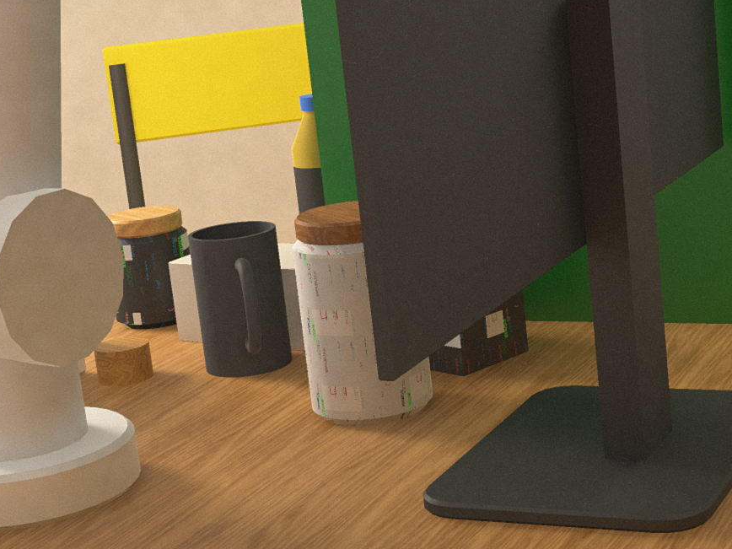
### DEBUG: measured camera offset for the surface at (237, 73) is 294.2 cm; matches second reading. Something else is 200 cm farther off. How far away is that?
494.2 cm.

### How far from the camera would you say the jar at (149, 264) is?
Approx. 146.8 cm.

